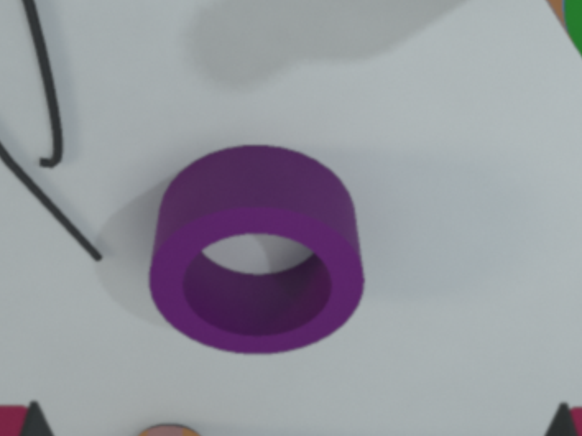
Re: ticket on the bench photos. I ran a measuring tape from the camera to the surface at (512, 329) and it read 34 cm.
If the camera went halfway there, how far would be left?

17 cm

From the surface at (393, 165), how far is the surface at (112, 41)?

11.1 cm

